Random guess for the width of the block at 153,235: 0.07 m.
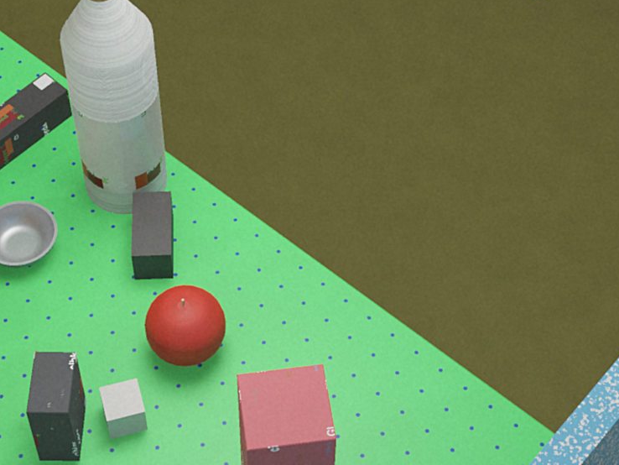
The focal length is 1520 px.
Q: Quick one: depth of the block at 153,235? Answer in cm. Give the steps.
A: True size ~ 4.1 cm
Endpoints: (132, 235), (173, 235)
Apparent size = 173 - 132 = 41 px
Distance = focal length * true size / apparent size = 1520 * 4.1 / 41 = 152.0 cm
